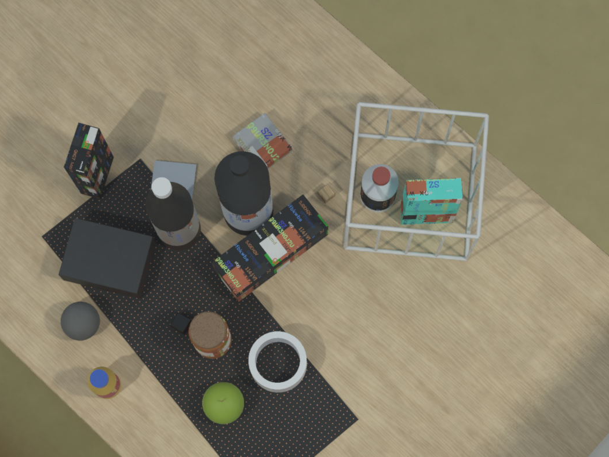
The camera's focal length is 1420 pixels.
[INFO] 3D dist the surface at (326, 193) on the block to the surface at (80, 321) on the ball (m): 0.5
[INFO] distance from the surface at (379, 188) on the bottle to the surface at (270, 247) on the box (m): 0.2
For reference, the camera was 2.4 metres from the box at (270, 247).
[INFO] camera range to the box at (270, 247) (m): 2.4
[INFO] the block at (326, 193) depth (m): 2.5
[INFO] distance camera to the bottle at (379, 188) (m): 2.4
